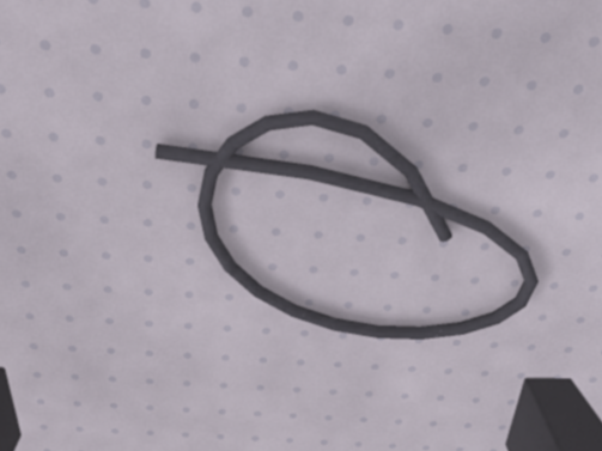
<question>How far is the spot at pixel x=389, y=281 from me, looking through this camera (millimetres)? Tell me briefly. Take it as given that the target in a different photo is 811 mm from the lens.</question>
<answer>Around 193 mm.</answer>
